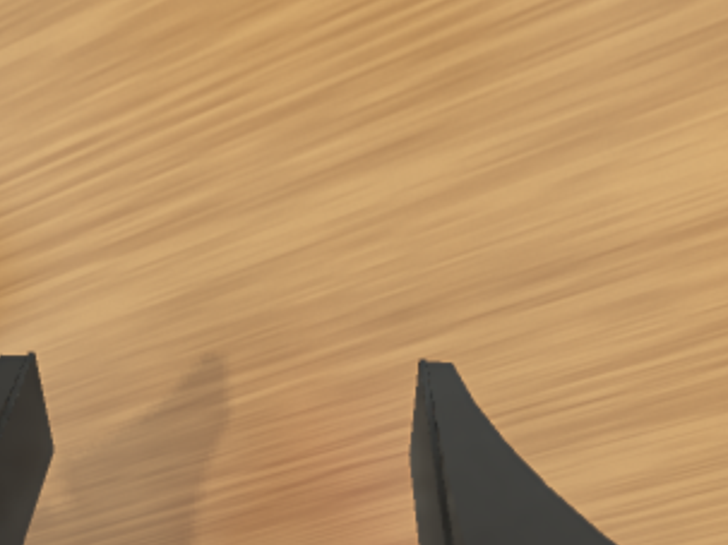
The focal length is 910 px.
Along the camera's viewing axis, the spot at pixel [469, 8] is 6 in out.
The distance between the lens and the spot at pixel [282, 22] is 6 in.
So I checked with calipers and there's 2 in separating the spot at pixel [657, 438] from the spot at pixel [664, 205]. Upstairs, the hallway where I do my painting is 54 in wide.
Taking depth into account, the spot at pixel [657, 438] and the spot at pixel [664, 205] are 2 in apart.
